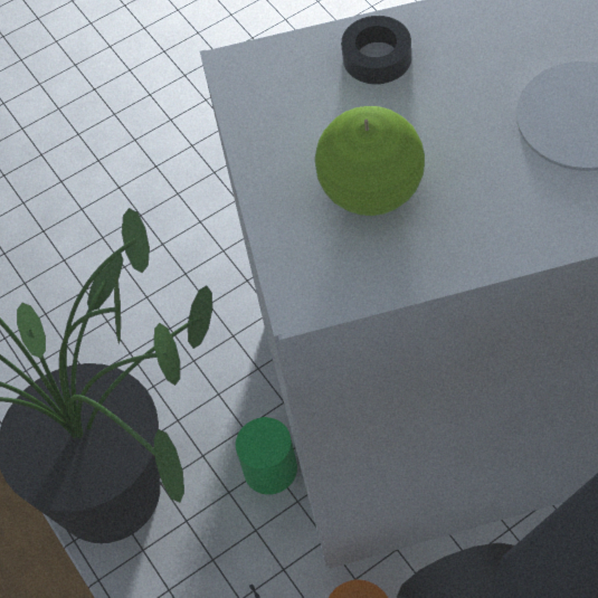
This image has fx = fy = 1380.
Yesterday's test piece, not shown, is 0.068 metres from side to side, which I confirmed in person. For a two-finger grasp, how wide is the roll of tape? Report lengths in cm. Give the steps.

Depth ≈ 105.5 cm
Edges: (342, 49), (410, 49)
Size in the image = 410 − 342 = 68 px
Physical size = depth × size in the image ÷ focal length = 105.5 × 68 ÷ 1380 = 5.2 cm
